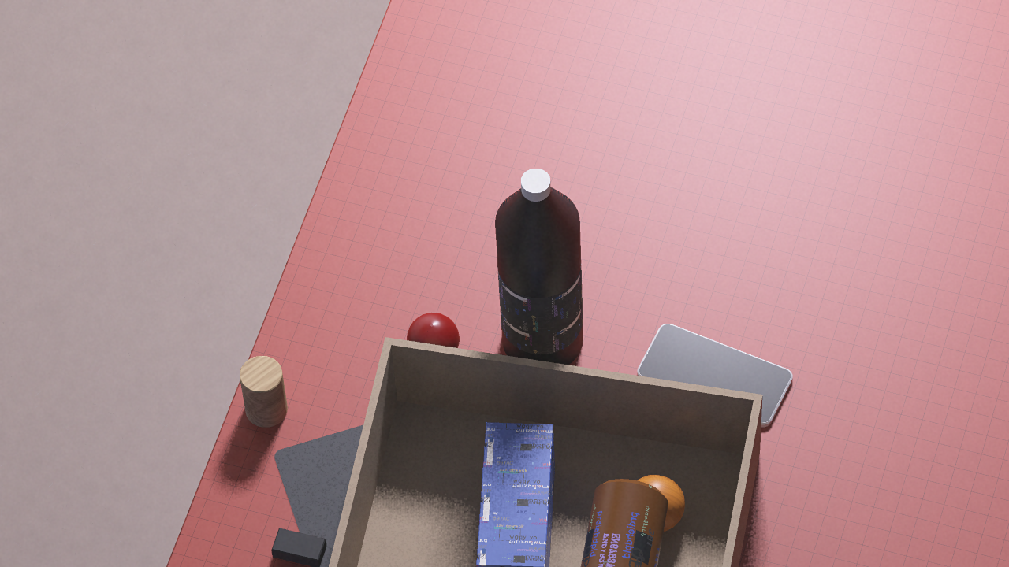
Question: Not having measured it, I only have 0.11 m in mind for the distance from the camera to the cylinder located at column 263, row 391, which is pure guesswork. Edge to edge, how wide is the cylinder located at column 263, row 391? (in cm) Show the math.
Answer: Depth ≈ 422.8 cm
Edge pixels: (243, 395), (283, 388)
Span in the image = √((283 - 243)² + (395 - 388)²) = 41 px
Focal length ≈ 4000 px
Real span = depth × span in the image / focal length = 422.8 × 41 / 4000 = 4.3 cm
